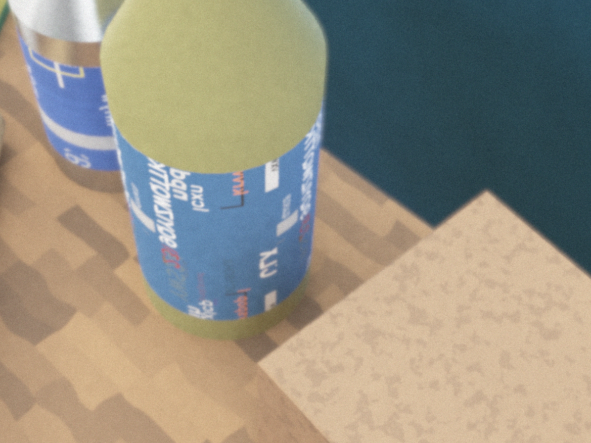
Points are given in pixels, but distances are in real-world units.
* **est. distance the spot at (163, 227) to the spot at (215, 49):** 2.9 in.
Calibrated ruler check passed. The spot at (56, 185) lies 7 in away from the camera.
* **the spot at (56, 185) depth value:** 7 in.
